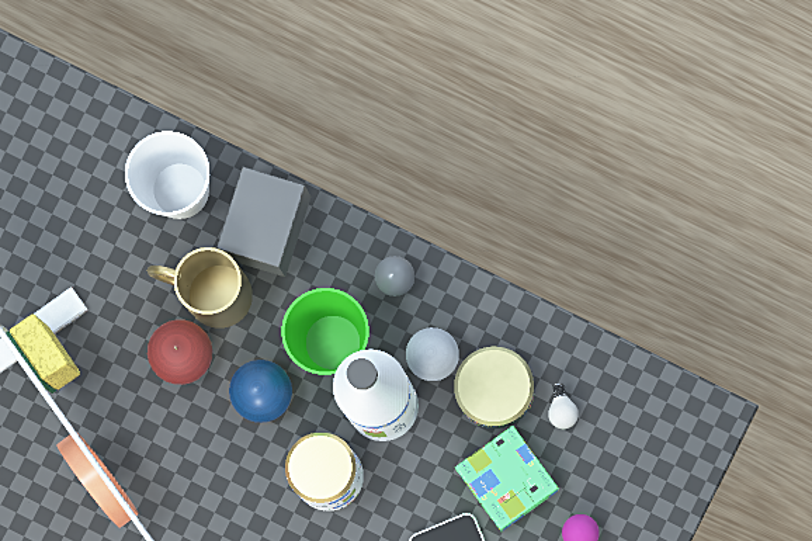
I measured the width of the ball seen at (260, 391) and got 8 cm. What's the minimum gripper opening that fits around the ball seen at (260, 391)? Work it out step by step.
Real size = 8.0 cm (given)
No estimate is needed, so the answer is 8.0 cm.
